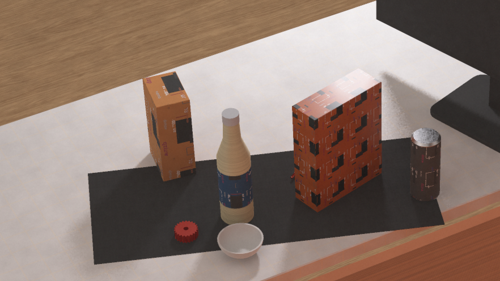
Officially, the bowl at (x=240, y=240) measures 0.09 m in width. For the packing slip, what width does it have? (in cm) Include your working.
True span = 9.0 cm (from the question)
There's nothing to calculate: the width is 9.0 cm.
